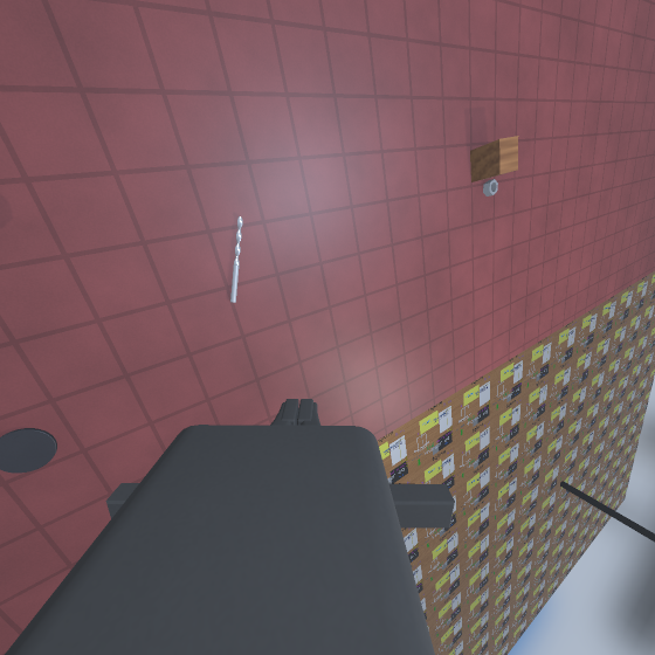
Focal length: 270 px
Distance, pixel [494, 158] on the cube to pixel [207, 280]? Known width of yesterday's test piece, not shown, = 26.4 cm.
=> Around 26 cm
